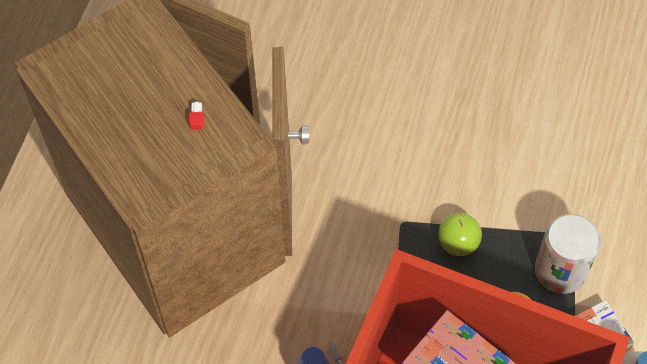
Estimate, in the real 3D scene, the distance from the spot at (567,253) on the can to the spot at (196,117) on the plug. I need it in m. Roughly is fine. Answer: Roughly 0.5 metres
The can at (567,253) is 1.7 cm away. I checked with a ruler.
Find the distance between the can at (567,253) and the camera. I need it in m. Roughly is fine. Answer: That 1.7 cm doesn't fit this picture. I'd estimate 1.7 metres.
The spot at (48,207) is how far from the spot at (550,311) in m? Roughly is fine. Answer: Roughly 0.8 metres
